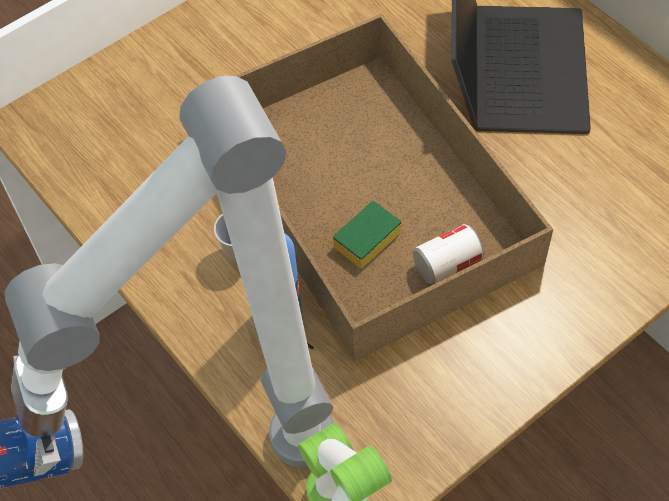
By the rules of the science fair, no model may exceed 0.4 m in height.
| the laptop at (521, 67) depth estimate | 2.3 m |
